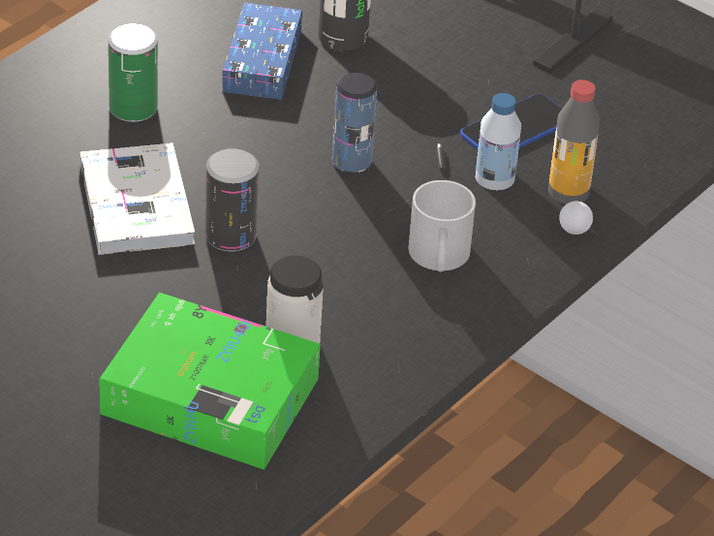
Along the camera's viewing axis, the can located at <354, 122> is 10.6 ft out.
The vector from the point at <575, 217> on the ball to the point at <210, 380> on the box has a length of 1.9 ft.
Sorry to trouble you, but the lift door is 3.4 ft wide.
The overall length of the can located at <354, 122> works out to 0.5 ft.
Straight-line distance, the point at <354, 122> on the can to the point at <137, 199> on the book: 1 ft.
